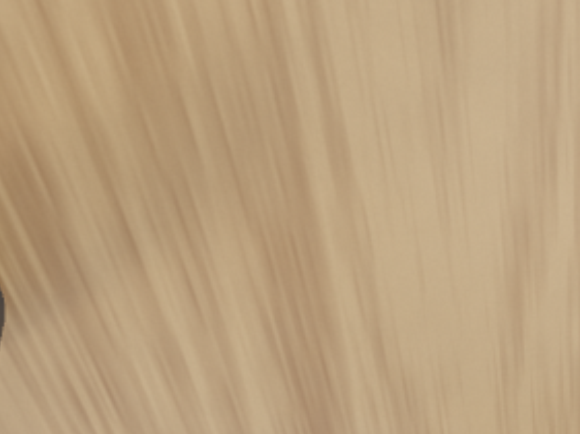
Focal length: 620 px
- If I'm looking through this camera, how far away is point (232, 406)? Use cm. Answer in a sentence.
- In camera coordinates, point (232, 406) has a depth of 16.5 cm.
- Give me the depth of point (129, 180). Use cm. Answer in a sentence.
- The distance from the camera to point (129, 180) is 14 cm.
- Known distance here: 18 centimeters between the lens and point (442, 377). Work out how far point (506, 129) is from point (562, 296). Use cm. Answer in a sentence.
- The straight-line distance between point (506, 129) and point (562, 296) is 5.5 cm.
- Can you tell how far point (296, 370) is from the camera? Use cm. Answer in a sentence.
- The depth at point (296, 370) is 16.4 cm.
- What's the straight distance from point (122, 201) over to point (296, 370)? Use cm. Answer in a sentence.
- In the real scene, point (122, 201) and point (296, 370) are separated by 6.5 cm, point to point.
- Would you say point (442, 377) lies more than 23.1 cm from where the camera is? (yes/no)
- No
